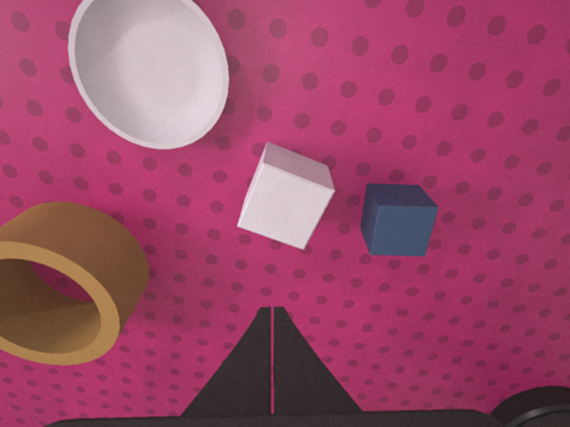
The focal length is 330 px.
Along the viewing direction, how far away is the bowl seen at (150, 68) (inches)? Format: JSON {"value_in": 6.9}
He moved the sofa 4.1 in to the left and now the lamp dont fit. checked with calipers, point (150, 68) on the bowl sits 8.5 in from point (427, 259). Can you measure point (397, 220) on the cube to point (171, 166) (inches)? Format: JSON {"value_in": 5.5}
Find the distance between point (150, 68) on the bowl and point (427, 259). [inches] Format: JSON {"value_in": 8.5}
